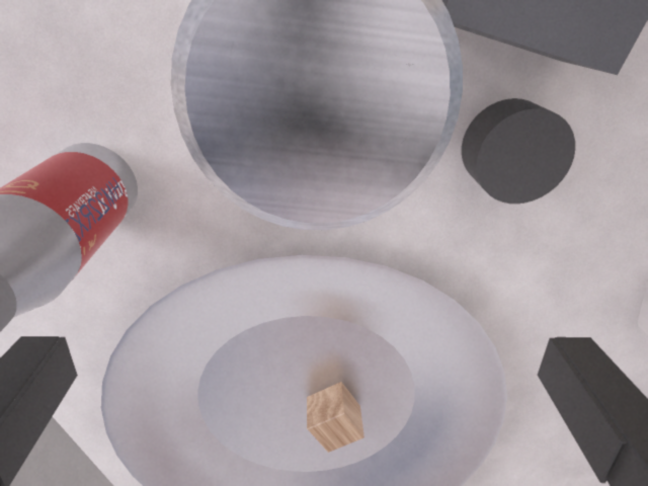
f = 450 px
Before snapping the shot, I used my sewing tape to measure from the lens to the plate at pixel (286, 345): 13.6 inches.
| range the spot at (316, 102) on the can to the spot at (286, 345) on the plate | 10 inches. |
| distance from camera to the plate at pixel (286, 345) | 13.6 inches. |
